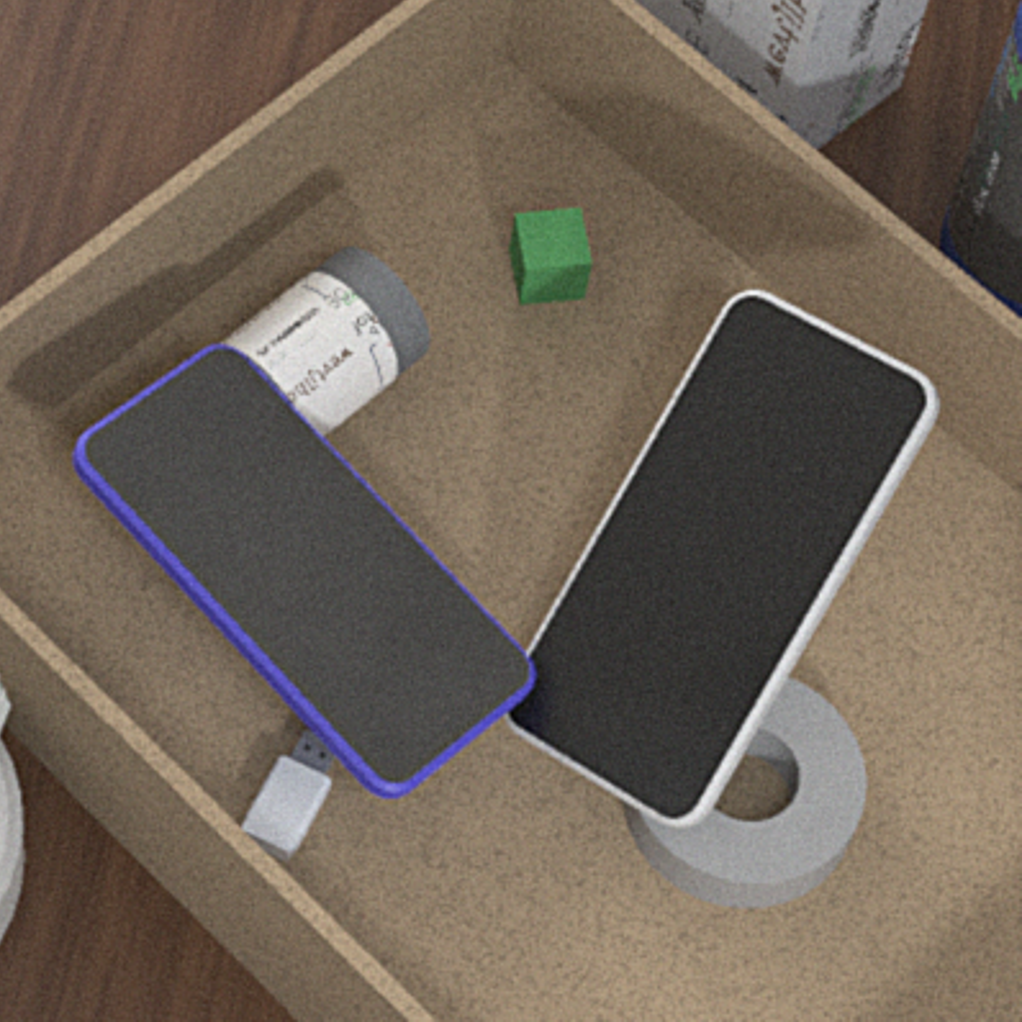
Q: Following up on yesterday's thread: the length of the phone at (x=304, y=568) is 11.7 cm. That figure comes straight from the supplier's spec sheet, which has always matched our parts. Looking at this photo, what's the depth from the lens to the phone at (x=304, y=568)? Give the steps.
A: Physical size = 11.7 cm (given)
Opposite edges: (144, 392), (467, 744)
Size in pixels = √((467 - 144)² + (744 - 392)²) = 478 px
Focal length ≈ 3690 px
Depth = focal length · physical size / size in pixels = 3690 · 11.7 / 478 = 90.3 cm
